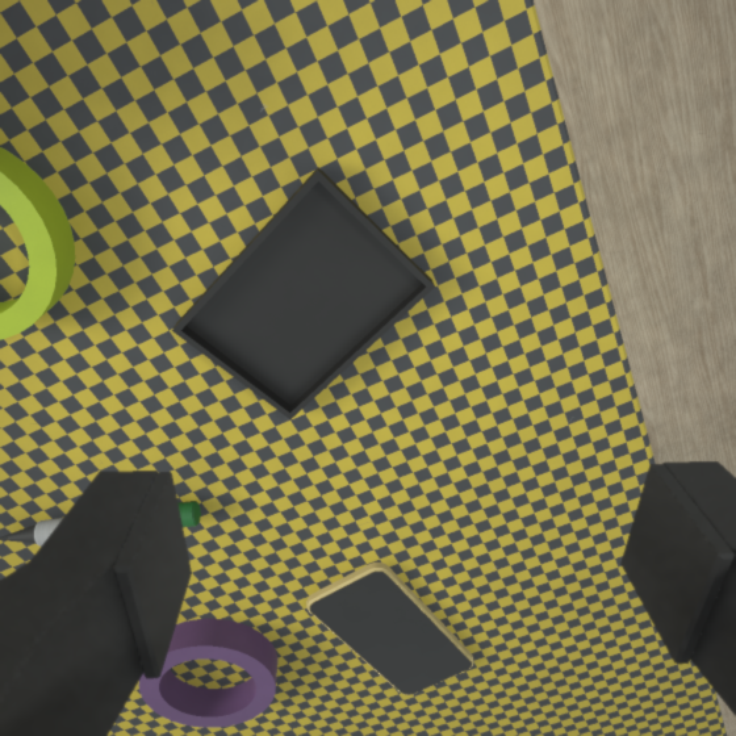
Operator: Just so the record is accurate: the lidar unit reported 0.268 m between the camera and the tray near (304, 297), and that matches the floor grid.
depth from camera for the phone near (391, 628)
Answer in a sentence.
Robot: It's 0.379 m away.
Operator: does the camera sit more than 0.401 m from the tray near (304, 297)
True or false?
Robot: false
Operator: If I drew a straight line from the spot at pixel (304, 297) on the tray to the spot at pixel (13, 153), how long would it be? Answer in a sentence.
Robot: It comes to 0.132 m.
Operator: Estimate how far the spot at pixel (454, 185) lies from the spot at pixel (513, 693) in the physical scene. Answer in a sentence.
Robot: It comes to 0.382 m.
